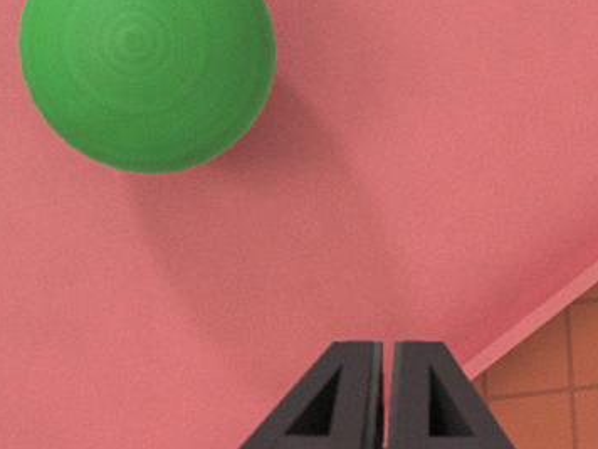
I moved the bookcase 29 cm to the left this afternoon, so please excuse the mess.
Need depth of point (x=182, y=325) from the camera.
20.1 cm
